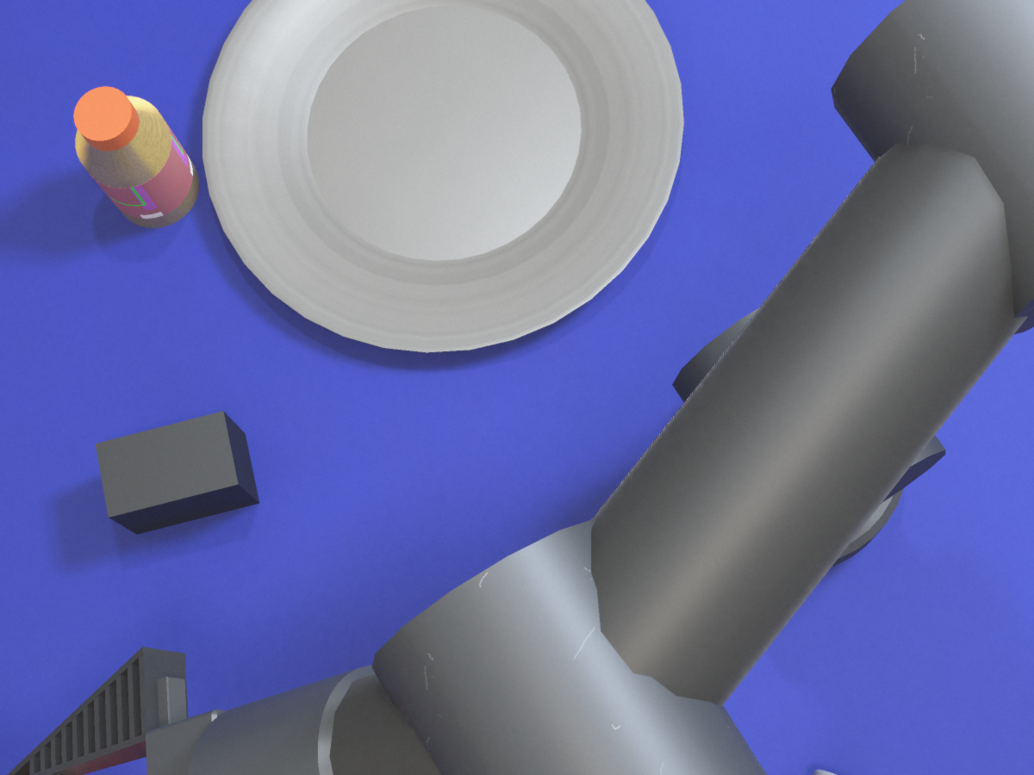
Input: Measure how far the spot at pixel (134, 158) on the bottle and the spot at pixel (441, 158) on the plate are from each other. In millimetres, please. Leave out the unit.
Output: 170
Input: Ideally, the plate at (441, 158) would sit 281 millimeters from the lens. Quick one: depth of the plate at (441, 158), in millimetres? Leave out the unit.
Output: 921
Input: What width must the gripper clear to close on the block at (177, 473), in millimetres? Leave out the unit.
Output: 77
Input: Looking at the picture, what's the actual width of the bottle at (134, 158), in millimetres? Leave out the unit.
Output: 47
